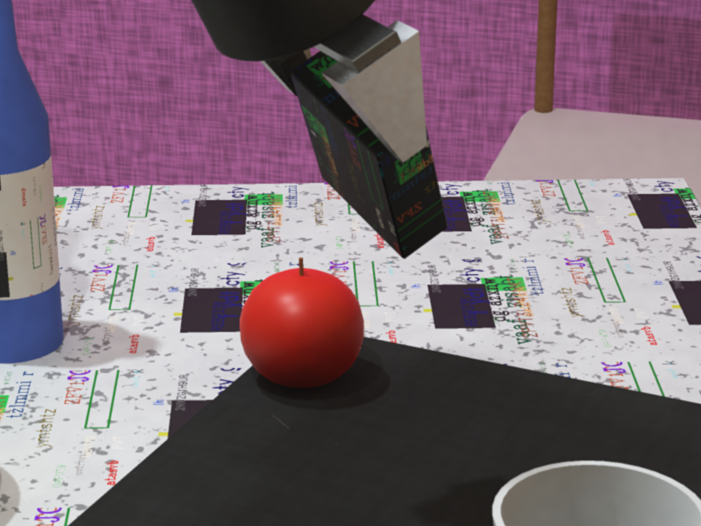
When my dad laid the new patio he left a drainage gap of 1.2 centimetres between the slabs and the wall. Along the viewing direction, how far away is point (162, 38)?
327.5 centimetres or so.
